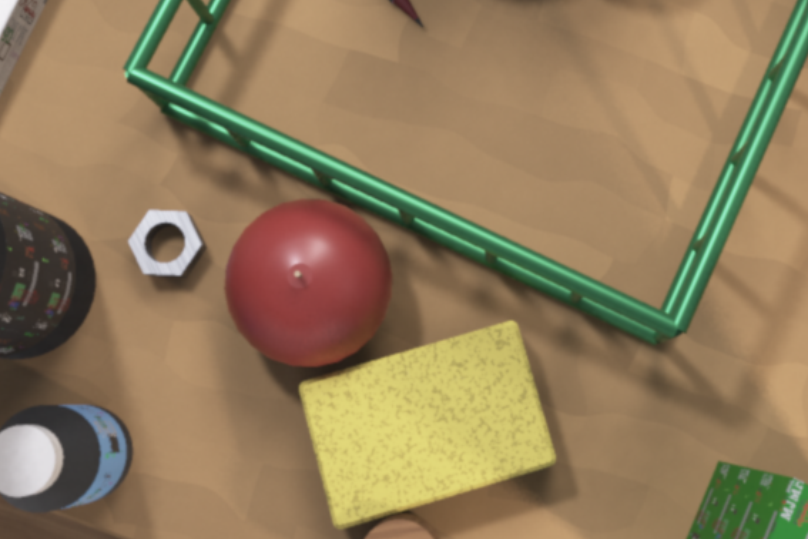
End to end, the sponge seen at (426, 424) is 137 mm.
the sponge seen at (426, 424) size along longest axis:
137 mm.
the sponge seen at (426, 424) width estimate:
89 mm.
